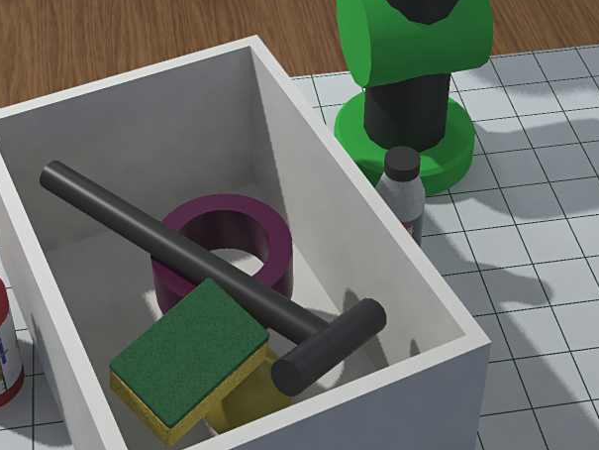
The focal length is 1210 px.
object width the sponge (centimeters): 7
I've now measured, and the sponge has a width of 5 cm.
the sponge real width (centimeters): 5
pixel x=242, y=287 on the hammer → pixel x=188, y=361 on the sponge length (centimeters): 5.3
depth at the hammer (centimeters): 63.2
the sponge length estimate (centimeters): 7.4
